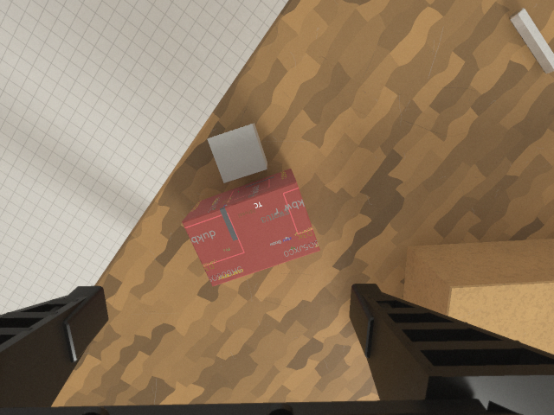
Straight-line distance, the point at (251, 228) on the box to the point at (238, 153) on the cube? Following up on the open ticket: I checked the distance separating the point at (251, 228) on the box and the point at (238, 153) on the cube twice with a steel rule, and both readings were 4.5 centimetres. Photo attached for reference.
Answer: 4.5 centimetres
